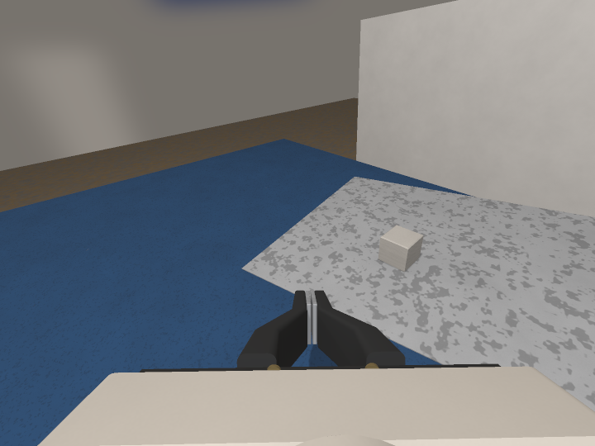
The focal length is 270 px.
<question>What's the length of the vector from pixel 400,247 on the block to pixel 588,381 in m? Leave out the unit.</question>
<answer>0.15</answer>
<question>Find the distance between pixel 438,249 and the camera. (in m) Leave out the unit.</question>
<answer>0.303</answer>
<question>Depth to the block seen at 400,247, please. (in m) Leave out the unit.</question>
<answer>0.267</answer>
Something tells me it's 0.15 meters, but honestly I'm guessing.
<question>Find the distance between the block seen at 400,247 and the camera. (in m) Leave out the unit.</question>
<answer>0.267</answer>
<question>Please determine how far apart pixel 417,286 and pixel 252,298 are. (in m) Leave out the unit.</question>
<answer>0.16</answer>
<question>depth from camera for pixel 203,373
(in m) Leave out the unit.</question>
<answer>0.087</answer>
